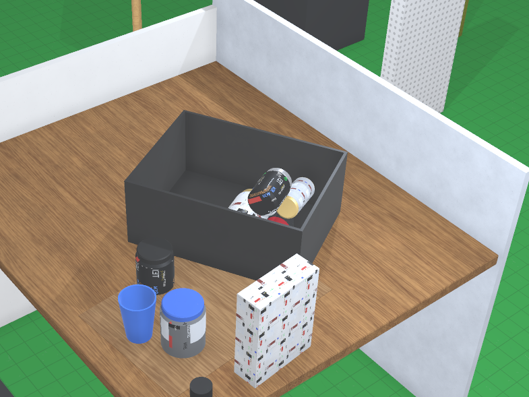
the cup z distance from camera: 186 cm
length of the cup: 12 cm
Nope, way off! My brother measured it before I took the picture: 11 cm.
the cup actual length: 11 cm
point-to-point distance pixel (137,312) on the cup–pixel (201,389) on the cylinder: 18 cm
